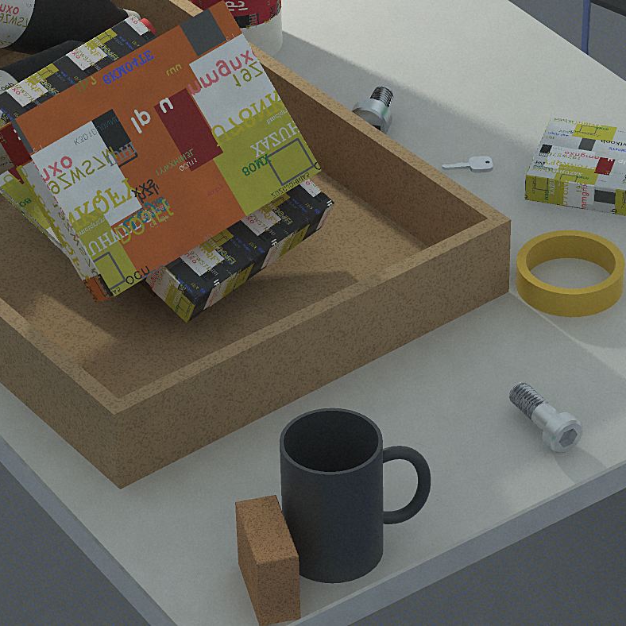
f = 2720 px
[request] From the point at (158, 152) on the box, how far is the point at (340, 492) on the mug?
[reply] 39 centimetres.
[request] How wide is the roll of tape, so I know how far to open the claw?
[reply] 9 centimetres.
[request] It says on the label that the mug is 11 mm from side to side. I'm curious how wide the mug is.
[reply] That 11 mm doesn't fit this picture. I'd estimate 11 centimetres.
